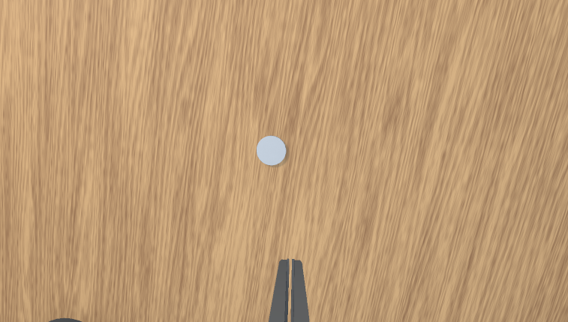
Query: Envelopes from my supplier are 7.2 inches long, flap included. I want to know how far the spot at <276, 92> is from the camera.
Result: The camera sees the spot at <276, 92> at a depth of 10.3 inches.
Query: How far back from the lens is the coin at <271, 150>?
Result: The depth at the coin at <271, 150> is 10.5 inches.
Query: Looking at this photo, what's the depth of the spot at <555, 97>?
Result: Seen from the camera, the spot at <555, 97> lies at a depth of 9.4 inches.
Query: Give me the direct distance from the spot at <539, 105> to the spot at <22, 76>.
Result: A string stretched from the spot at <539, 105> to the spot at <22, 76> would measure 16.8 inches.
